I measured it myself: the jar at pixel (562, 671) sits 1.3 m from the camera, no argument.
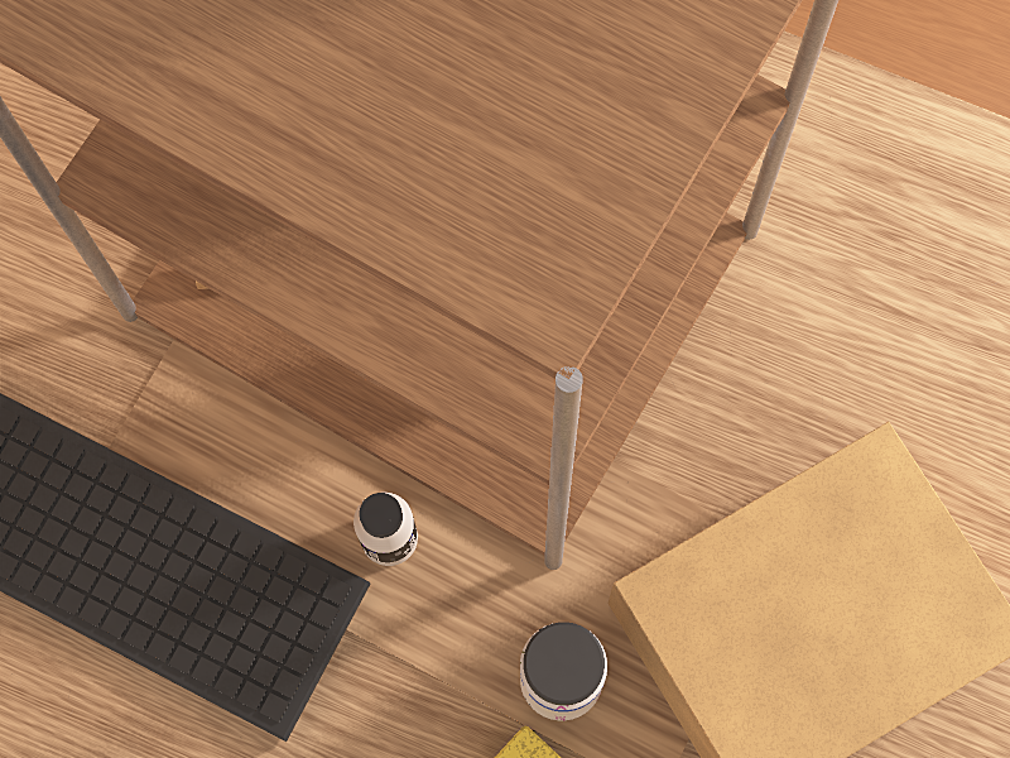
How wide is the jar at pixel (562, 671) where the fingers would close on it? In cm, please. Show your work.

Depth ~ 130.0 cm (from the question)
Endpoints: (520, 670), (606, 670)
Apparent size = 606 - 520 = 86 px
Focal length ~ 1930 px
Real size = depth * apparent size / focal length = 130.0 * 86 / 1930 = 5.8 cm
